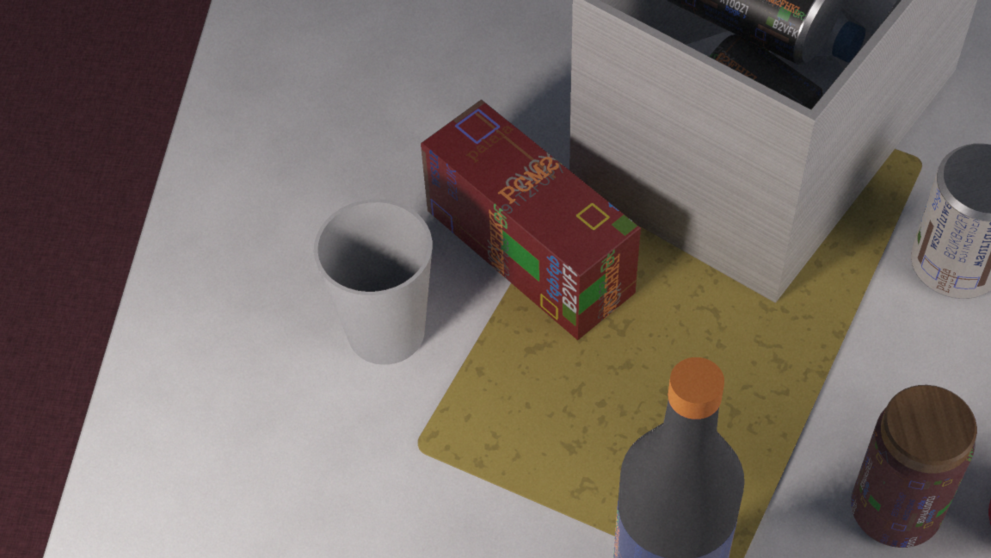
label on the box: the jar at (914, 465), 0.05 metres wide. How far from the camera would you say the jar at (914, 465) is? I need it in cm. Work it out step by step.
Actual size = 5.0 cm (your figure)
Edges: (868, 445), (957, 486)
Size in the image = √((957 - 868)² + (486 - 445)²) = 98 px
Focal length ≈ 1620 px
Distance from the camera = focal length · actual size / size in the image = 1620 · 5.0 / 98 = 82.7 cm
